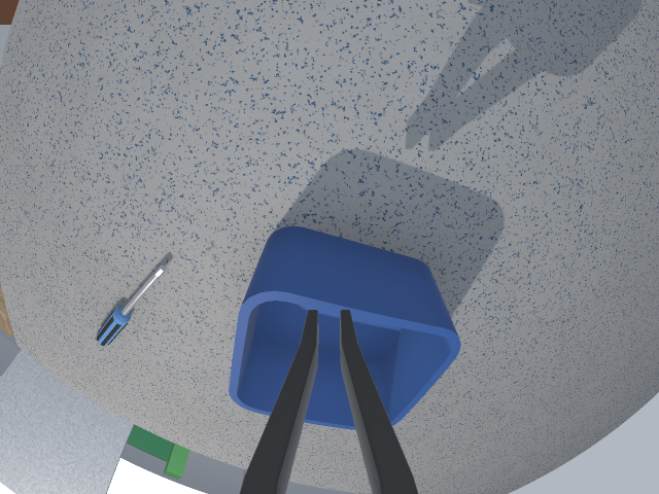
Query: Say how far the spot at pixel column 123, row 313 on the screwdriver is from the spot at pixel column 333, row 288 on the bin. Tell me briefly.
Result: Close to 21 centimetres.
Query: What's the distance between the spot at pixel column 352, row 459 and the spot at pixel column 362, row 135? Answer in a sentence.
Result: The distance is about 45 centimetres.
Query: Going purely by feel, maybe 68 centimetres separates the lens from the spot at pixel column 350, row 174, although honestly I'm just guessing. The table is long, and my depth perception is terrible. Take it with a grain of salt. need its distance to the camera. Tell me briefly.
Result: Approximately 19 centimetres.
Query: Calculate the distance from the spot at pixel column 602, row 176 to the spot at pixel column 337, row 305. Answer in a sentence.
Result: My estimate is 24 centimetres.
